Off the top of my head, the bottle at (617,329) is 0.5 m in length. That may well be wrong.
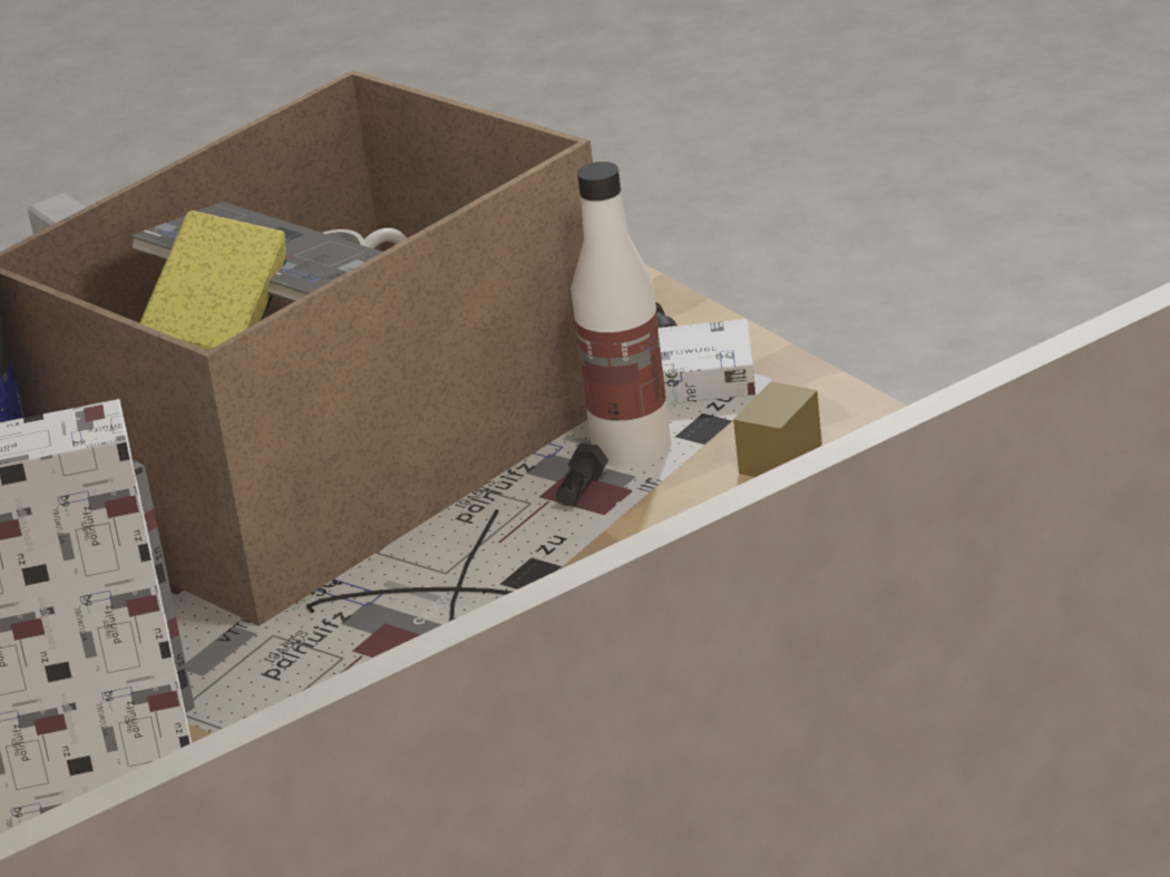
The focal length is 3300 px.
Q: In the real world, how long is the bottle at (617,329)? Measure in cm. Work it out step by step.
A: Depth ≈ 241.3 cm
Opposite edges: (597, 161), (633, 466)
Span in pixels = sqrt((633 - 597)^2 + (466 - 161)^2) = 307 px
Actual span = depth * span in pixels / focal length = 241.3 * 307 / 3300 = 22.4 cm
